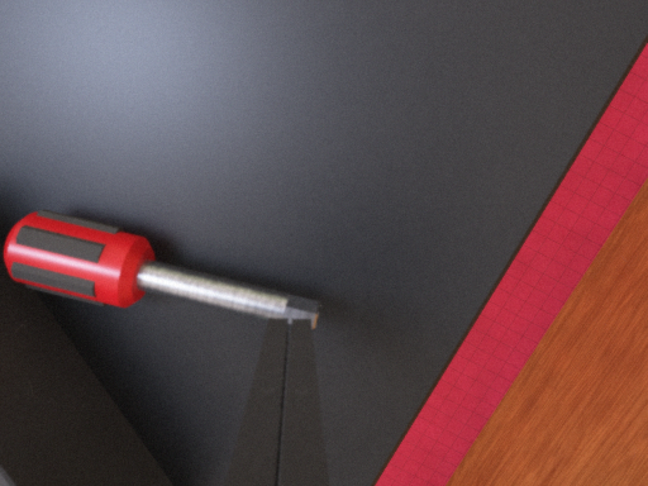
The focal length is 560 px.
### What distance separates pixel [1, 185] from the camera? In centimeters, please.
About 18.6 centimetres

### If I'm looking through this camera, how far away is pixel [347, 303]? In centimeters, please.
About 18.3 centimetres

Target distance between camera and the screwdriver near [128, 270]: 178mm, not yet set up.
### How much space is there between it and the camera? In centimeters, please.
About 16.6 centimetres

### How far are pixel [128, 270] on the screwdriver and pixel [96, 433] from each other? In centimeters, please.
About 6 centimetres

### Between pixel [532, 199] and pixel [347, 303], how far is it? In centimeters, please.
About 6.6 centimetres

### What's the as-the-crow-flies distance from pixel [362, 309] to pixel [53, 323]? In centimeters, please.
About 10.6 centimetres

